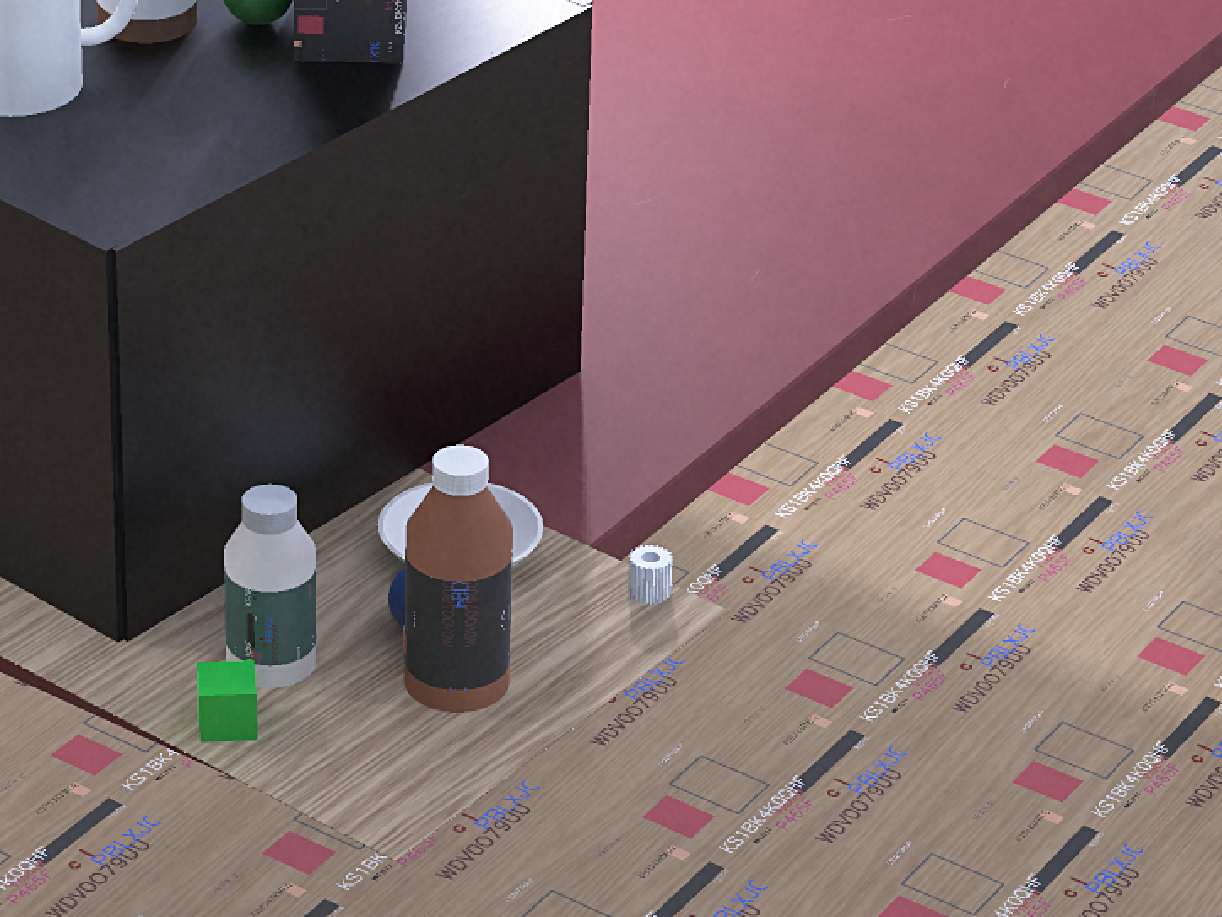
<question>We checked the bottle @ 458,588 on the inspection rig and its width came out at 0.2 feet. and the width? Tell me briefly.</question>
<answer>Using the given value, 0.2 feet.</answer>
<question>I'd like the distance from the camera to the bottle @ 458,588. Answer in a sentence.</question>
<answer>The camera is 8.3 feet from the bottle @ 458,588.</answer>
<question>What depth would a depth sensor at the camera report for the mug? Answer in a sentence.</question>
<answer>That's 8.5 feet.</answer>
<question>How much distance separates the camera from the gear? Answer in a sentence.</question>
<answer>It's 8.8 feet away.</answer>
